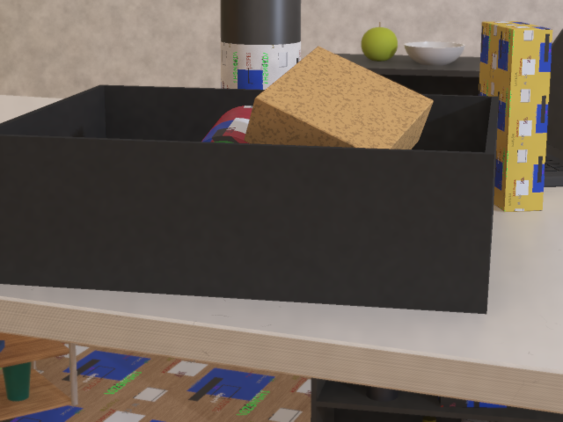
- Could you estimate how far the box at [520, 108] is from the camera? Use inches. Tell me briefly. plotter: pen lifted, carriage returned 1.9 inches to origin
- Relative to the camera, the box at [520, 108] sits at a depth of 45.5 inches.
